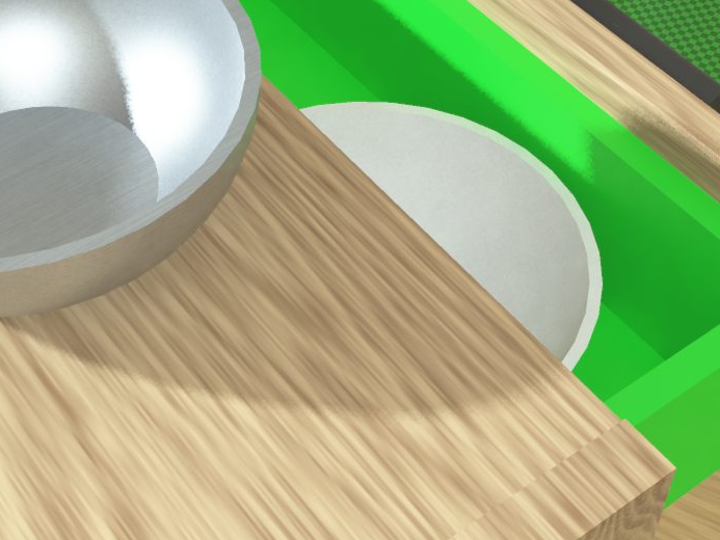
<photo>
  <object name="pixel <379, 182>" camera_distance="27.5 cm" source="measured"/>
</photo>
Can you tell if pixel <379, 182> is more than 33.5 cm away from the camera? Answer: nope
